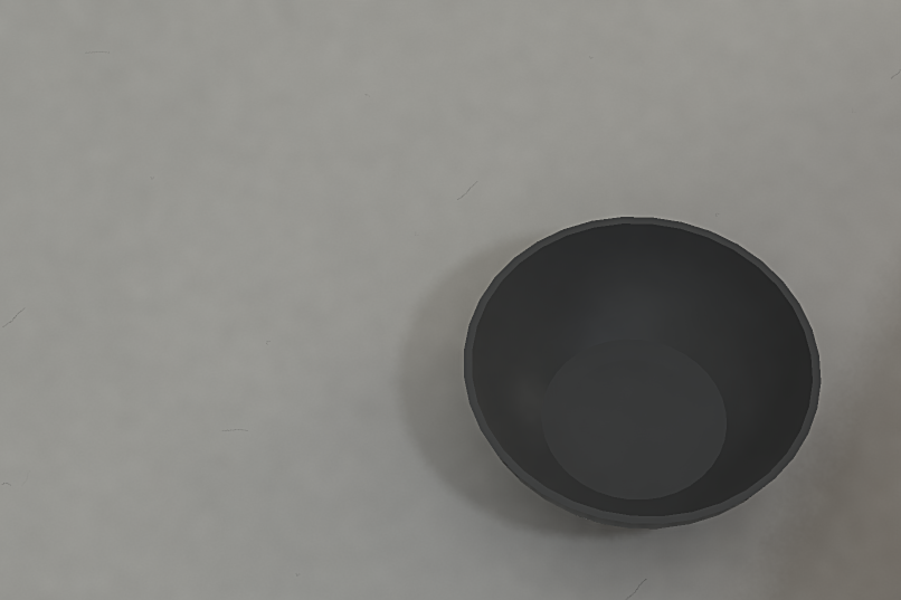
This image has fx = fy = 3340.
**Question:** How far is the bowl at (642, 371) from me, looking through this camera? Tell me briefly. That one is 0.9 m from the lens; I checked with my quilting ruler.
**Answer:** The bowl at (642, 371) has a depth from the camera of 0.9 m.

